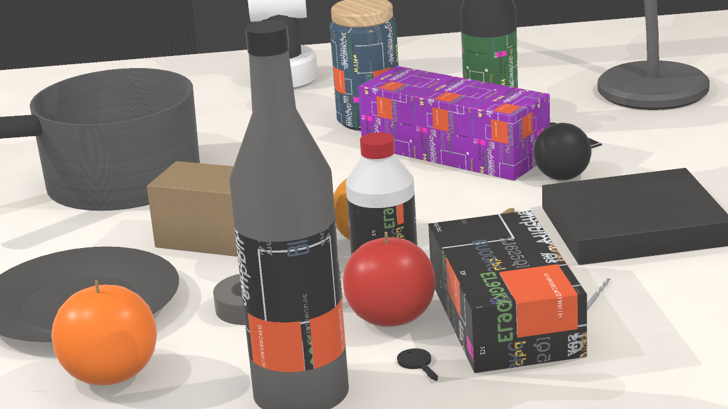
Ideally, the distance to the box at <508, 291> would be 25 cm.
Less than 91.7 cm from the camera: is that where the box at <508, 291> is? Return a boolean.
False
